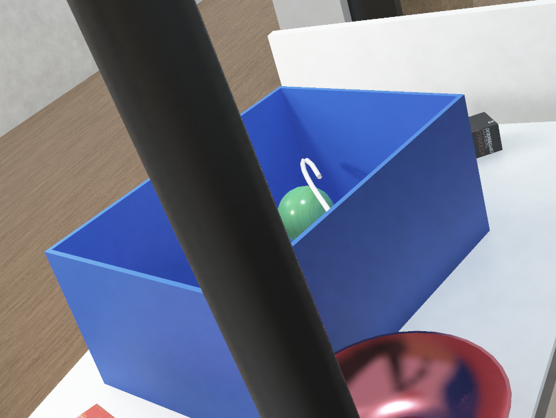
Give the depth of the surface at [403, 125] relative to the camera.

The distance from the camera to the surface at [403, 125] is 1.034 meters.

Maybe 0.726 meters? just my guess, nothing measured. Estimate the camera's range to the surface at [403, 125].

The surface at [403, 125] is at a depth of 1.034 meters.

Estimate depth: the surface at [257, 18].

The distance from the camera to the surface at [257, 18] is 5.222 meters.

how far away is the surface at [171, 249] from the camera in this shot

The depth at the surface at [171, 249] is 1.027 meters.

